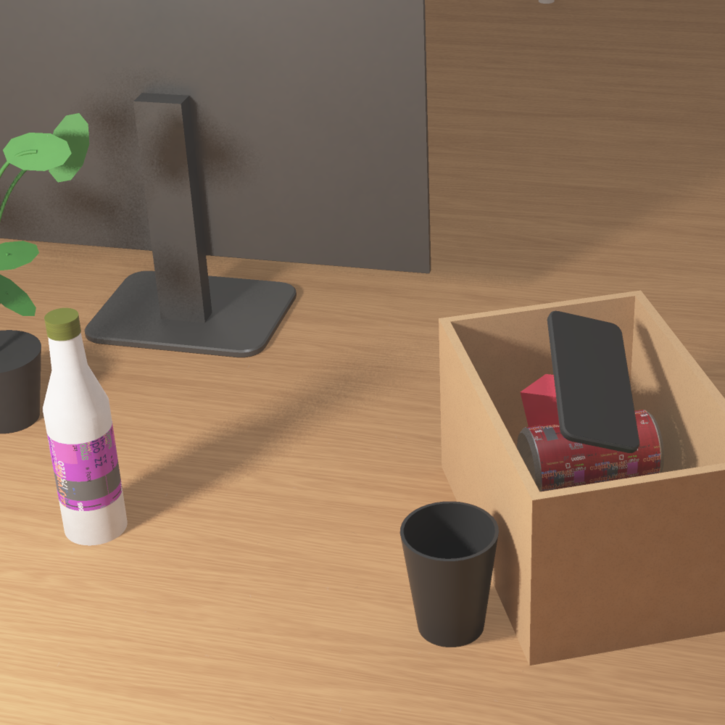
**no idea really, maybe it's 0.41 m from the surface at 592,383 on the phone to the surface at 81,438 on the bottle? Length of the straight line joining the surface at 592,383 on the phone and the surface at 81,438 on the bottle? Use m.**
0.46

